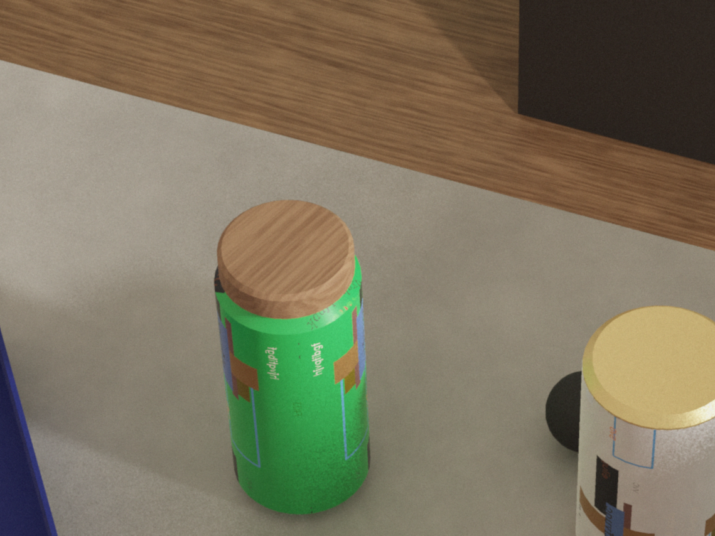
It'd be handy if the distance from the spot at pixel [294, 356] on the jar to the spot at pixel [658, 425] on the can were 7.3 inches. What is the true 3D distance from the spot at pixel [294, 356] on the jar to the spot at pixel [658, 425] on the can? About 6.1 inches
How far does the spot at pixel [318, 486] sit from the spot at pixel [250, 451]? About 1.4 inches
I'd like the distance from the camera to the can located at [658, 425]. About 44.3 inches
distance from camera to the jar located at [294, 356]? About 45.7 inches
